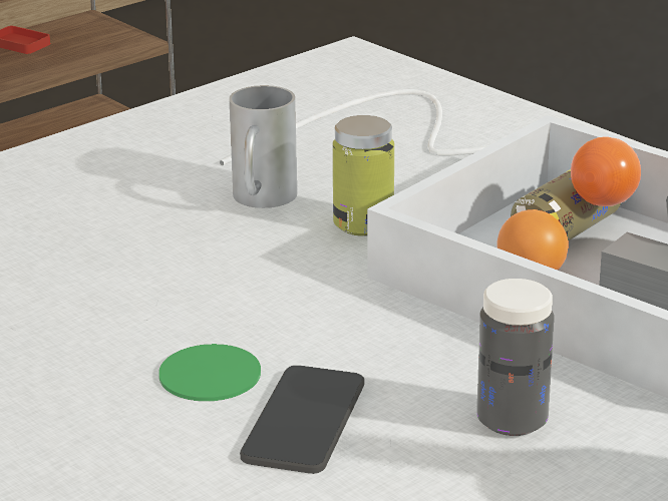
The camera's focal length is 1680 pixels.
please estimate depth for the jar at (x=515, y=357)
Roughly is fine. 1.4 meters.
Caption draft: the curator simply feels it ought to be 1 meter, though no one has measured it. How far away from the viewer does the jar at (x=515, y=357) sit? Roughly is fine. 1.4 meters.
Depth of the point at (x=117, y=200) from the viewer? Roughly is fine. 1.8 meters.
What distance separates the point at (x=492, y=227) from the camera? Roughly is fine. 1.7 meters.
